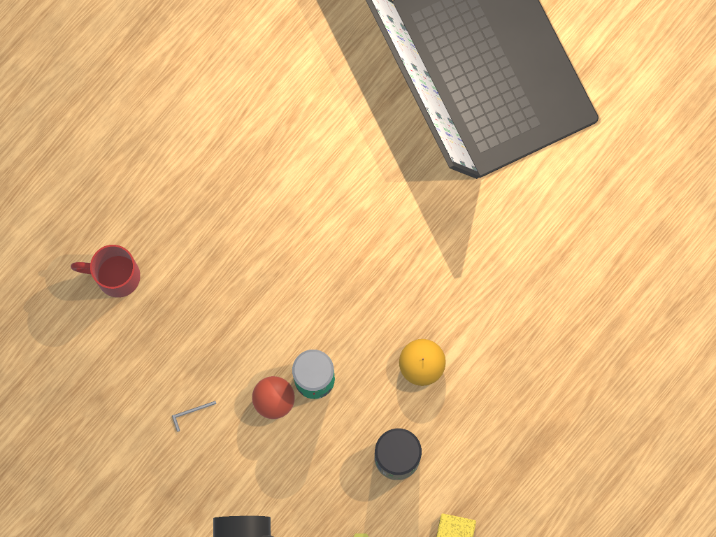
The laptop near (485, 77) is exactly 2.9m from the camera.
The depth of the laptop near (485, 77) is 2.9m.
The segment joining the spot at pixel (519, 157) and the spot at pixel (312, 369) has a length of 0.4m.
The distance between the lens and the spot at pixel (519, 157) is 2.88m.
